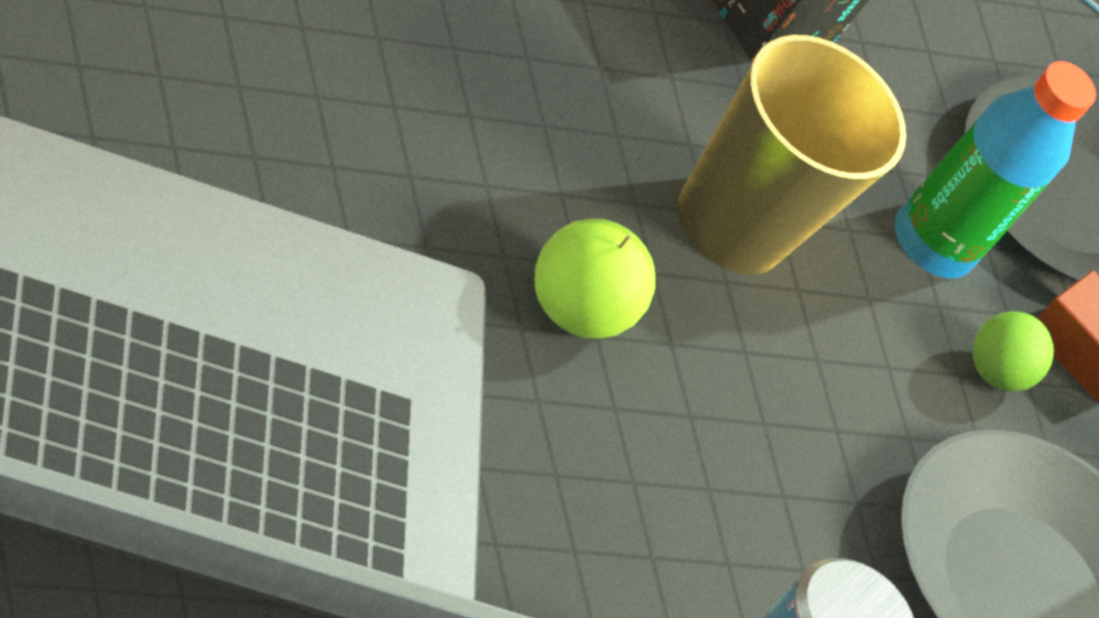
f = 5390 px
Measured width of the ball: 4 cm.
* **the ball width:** 4 cm
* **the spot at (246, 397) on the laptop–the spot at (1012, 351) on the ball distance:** 44 cm
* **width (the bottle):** 5 cm
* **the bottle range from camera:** 271 cm
